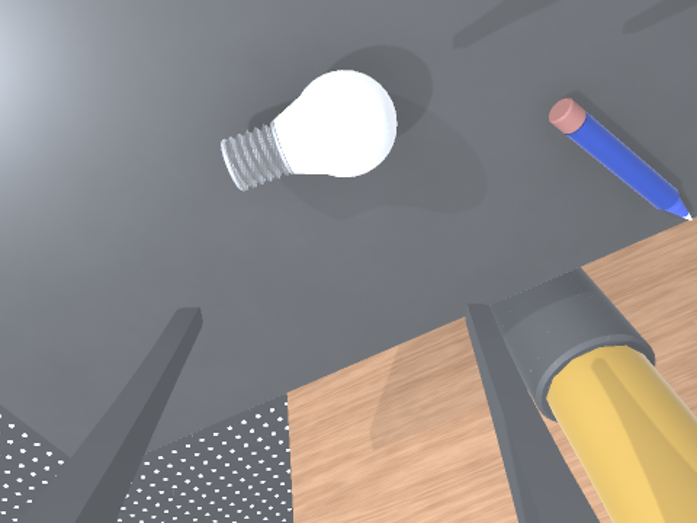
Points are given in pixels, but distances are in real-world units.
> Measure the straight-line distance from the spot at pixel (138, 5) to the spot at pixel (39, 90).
around 0.06 m
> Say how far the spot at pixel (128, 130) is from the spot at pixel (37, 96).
around 0.039 m
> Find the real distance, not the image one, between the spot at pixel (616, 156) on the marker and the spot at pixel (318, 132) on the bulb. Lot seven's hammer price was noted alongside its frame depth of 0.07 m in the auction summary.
around 0.167 m
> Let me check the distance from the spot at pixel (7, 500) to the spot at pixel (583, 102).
around 1.561 m
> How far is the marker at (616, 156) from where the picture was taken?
around 0.285 m
